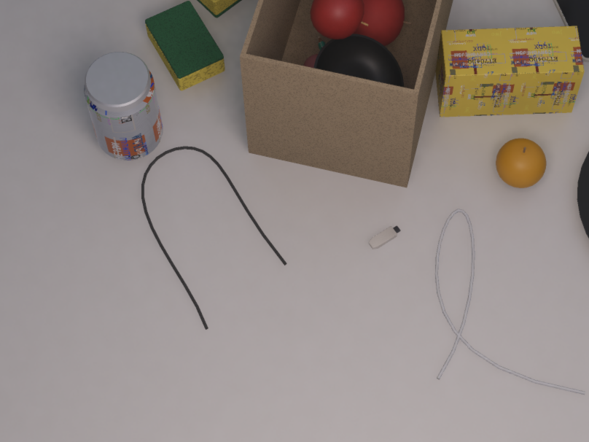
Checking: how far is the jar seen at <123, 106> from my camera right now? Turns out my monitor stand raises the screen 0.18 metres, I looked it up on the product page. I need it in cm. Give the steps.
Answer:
True size ≈ 7.8 cm
Endpoints: (90, 112), (156, 99)
Size in pixels = √((156 - 90)² + (112 - 99)²) = 67 px
Focal length ≈ 1390 px
Depth = focal length × true size / size in pixels = 1390 × 7.8 / 67 = 161.8 cm
